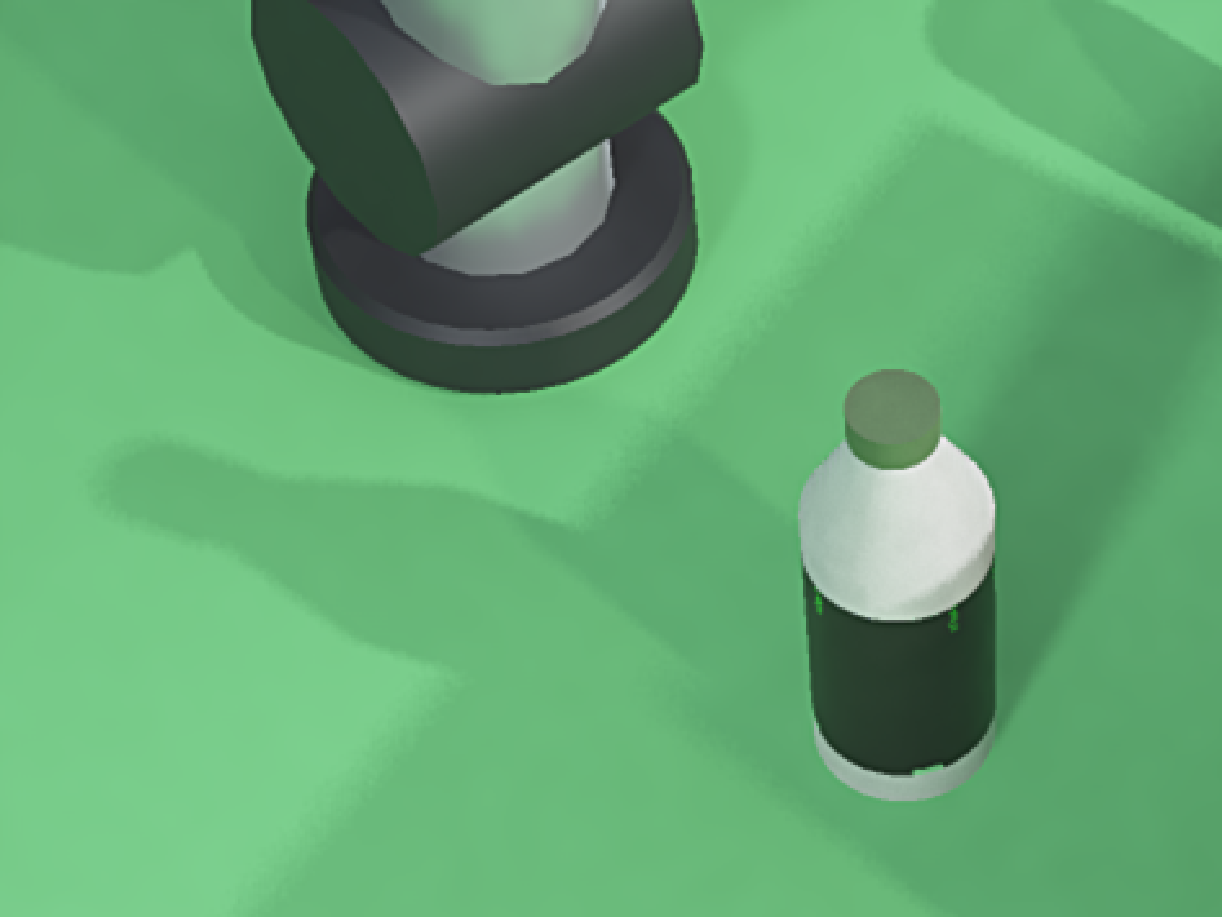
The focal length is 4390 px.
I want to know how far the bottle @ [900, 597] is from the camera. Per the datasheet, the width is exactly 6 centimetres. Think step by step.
Real size ≈ 6.0 cm (from the question)
Endpoints: (805, 586), (994, 583)
Size in the image = √((994 − 805)² + (586 − 583)²) = 189 px
Depth = focal length × real size / size in the image = 4390 × 6.0 / 189 = 139.4 cm
